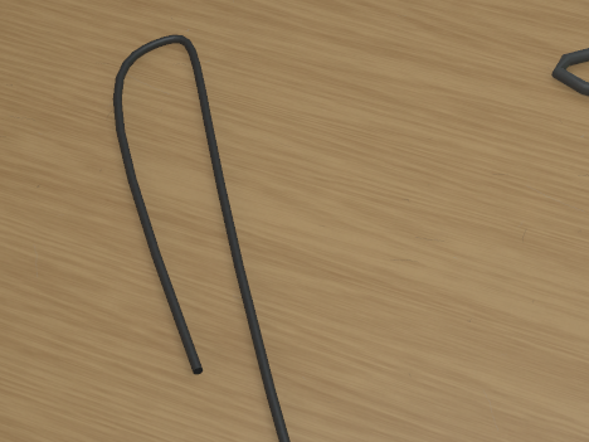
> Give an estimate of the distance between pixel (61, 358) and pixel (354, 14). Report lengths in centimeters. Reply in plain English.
As the crow flies, pixel (61, 358) to pixel (354, 14) is 20.4 cm.
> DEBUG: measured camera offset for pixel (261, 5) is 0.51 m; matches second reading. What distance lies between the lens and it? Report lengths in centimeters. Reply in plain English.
Pixel (261, 5) sits 51 cm from the camera.
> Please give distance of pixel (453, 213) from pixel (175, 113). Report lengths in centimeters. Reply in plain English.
The straight-line distance between pixel (453, 213) and pixel (175, 113) is 10.6 cm.
